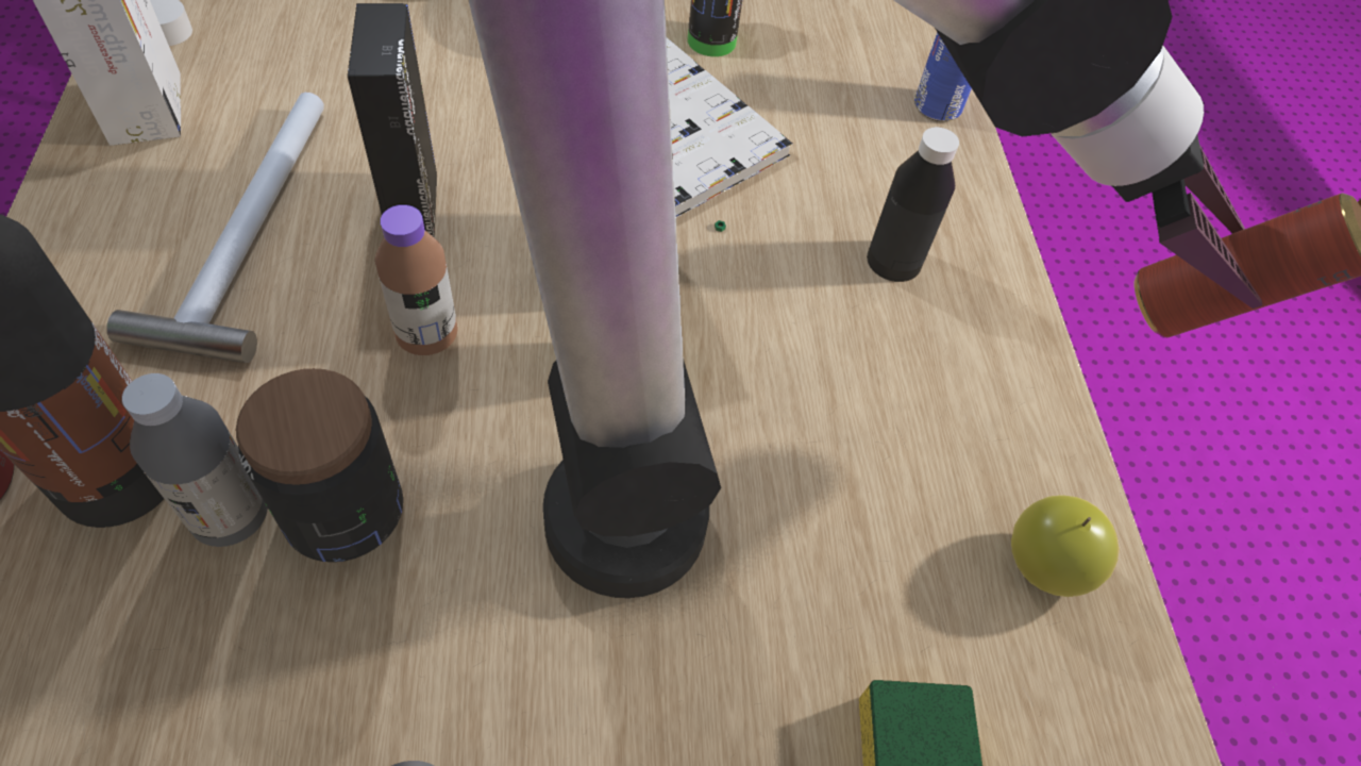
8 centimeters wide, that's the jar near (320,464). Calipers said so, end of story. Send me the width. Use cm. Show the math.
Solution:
Physical span = 8.0 cm (as stated)
There's nothing to calculate: the width is 8.0 cm.
